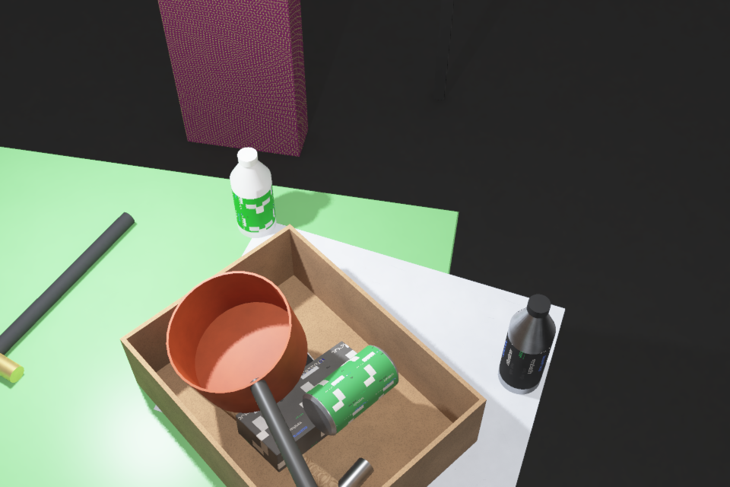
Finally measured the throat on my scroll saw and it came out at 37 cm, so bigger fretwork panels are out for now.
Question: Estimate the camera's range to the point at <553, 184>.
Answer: about 272.5 cm

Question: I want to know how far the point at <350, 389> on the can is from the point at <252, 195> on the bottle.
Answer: about 38.9 cm

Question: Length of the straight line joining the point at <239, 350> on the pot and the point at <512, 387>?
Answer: about 39.5 cm

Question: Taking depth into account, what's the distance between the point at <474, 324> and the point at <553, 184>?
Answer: about 144.9 cm

